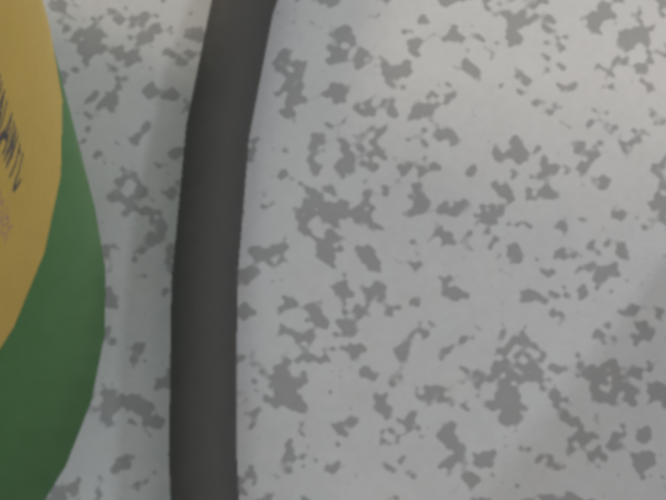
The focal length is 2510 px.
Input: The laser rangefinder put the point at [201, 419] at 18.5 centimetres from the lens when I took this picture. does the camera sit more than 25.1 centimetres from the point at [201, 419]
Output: Nope
